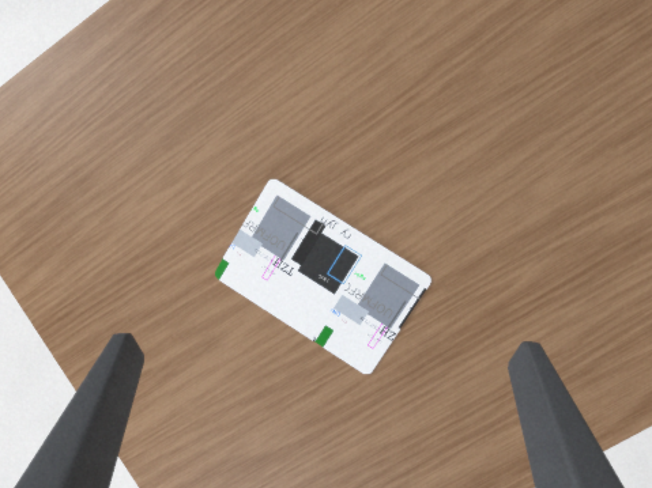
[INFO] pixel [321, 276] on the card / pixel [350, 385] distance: 52 millimetres.
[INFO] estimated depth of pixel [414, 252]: 208 millimetres.
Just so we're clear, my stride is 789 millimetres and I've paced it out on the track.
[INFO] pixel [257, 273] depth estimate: 217 millimetres.
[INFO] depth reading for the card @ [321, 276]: 213 millimetres.
